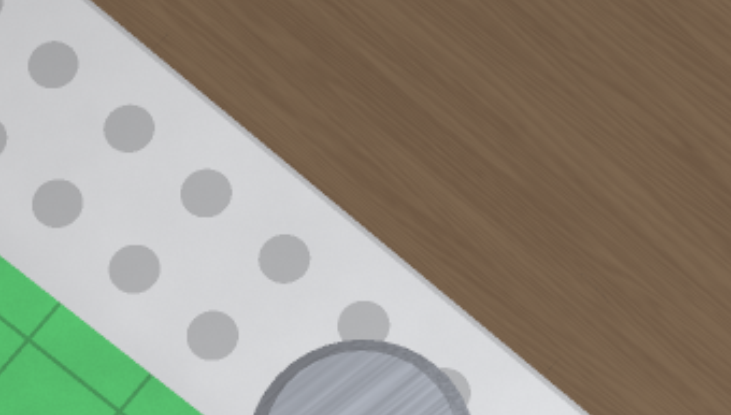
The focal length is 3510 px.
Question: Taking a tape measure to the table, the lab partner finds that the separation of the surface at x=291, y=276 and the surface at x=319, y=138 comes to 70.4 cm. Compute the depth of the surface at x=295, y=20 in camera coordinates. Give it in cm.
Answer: ~152.4 cm

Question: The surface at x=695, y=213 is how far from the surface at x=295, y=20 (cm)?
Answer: ~19.3 cm

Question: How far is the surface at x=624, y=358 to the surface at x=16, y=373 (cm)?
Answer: ~69.7 cm

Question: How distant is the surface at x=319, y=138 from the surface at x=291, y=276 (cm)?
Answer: 70.4 cm

